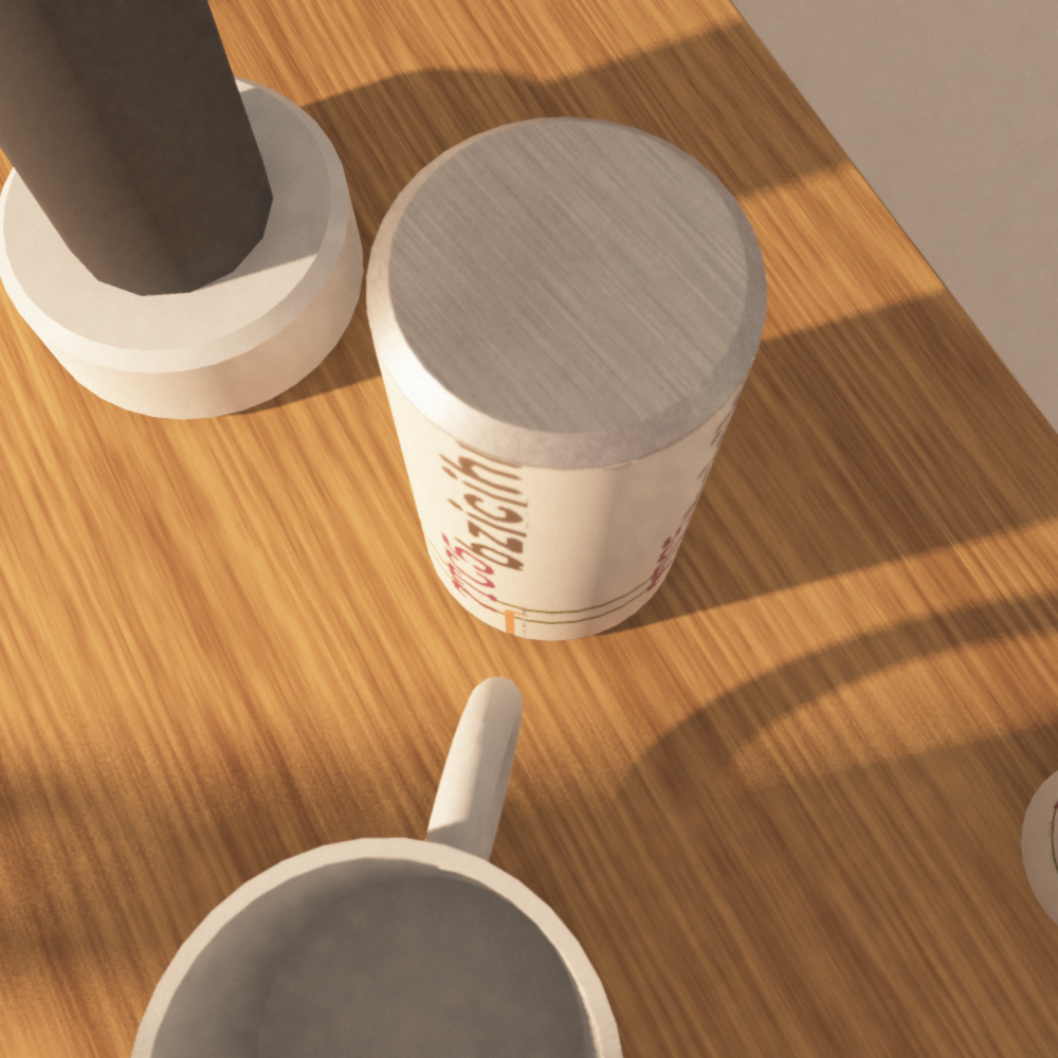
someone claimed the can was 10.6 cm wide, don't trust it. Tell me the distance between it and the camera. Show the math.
Real span ≈ 6.4 cm
Opposite edges: (367, 299), (720, 440)
Span in the image = √((720 − 367)² + (440 − 299)²) = 380 px
Focal length ≈ 1140 px
Depth = focal length × real span ÷ span in the image = 1140 × 6.4 ÷ 380 = 19.2 cm
